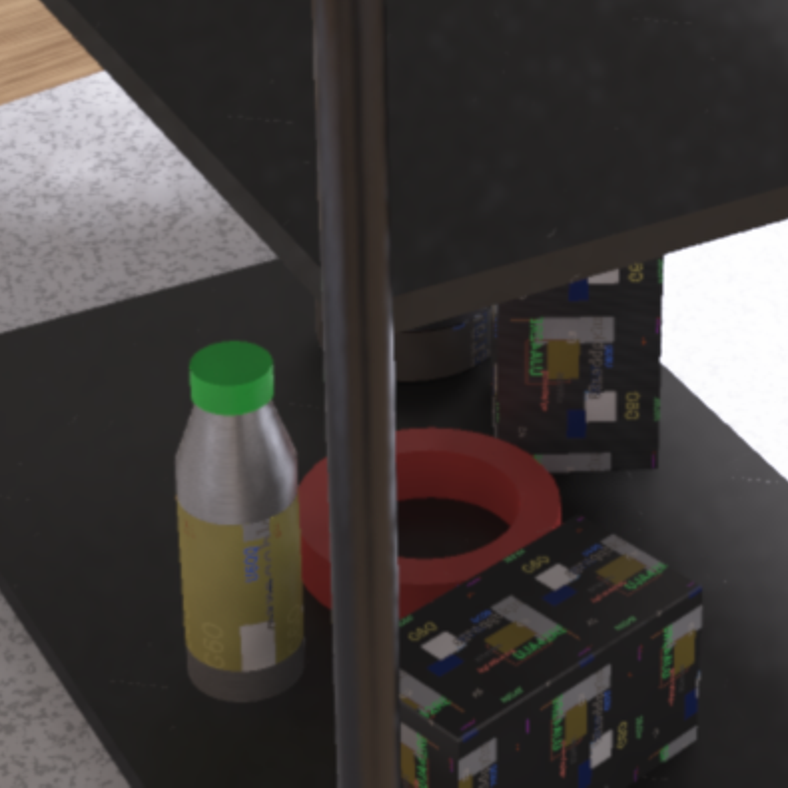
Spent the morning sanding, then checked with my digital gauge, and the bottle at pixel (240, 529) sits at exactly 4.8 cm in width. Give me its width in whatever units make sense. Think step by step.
Physical size = 4.8 cm (as stated)
No estimate is needed, so the answer is 4.8 cm.
